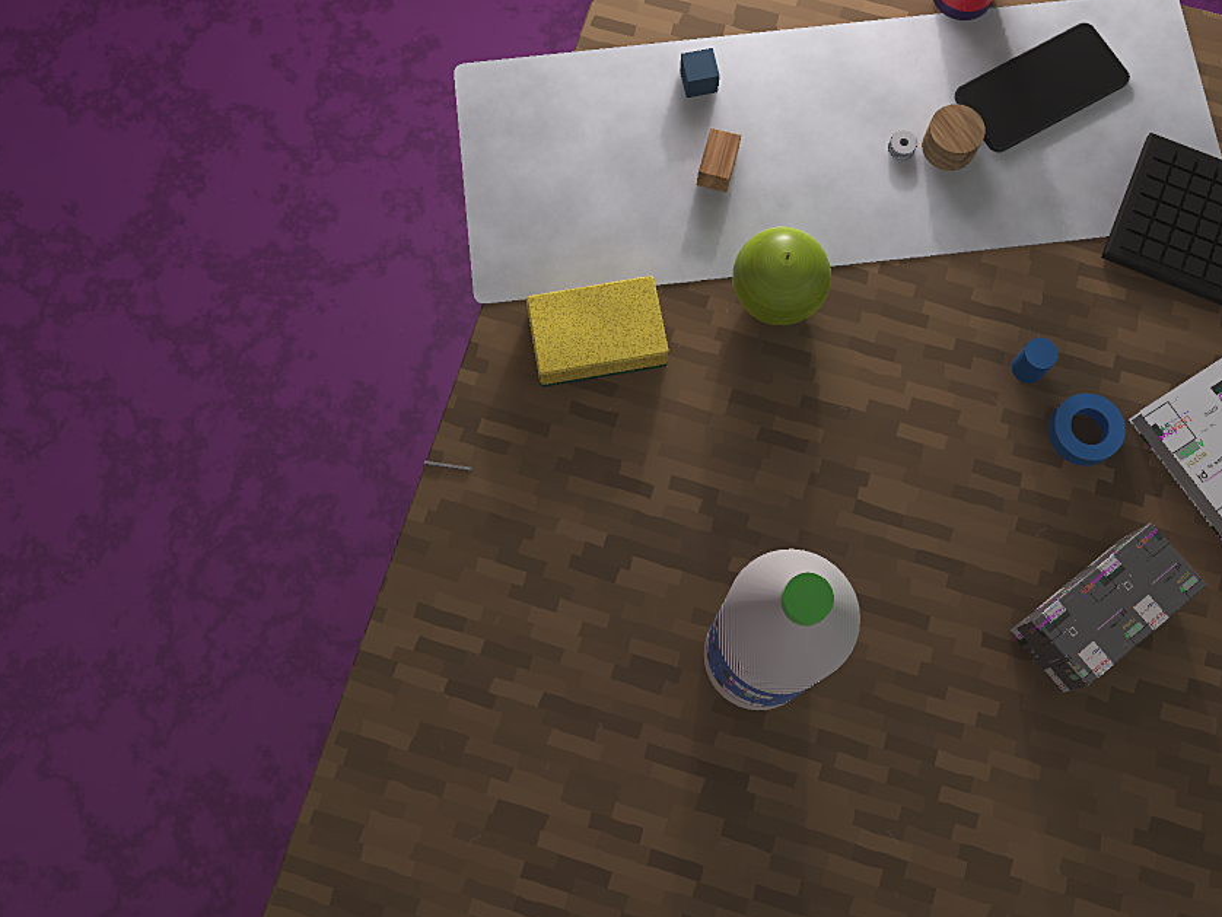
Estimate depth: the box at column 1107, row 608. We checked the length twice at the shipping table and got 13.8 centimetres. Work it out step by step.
Physical size ≈ 13.8 cm (your figure)
Edge pixels: (1040, 665), (1176, 550)
Apparent size = √((1176 - 1040)² + (665 - 550)²) = 178 px
Focal length ≈ 1350 px
Depth = focal length × physical size / apparent size = 1350 × 13.8 / 178 = 104.7 cm
